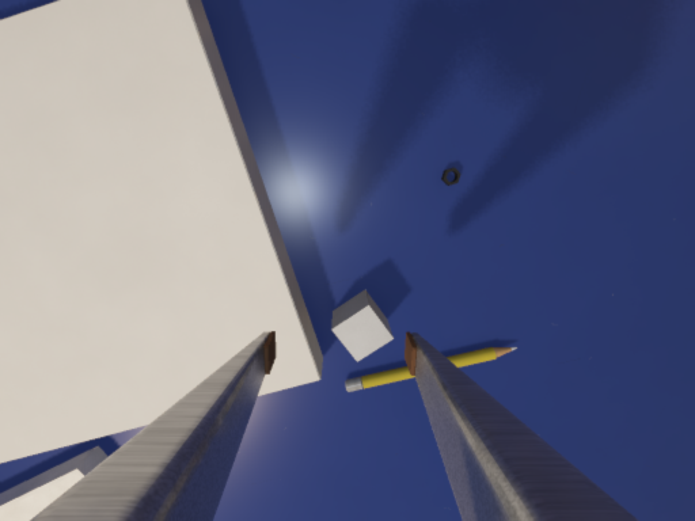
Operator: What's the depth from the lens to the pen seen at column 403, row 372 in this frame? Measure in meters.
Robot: 0.224 m.
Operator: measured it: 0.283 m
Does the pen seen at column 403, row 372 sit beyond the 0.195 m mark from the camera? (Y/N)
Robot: Y.
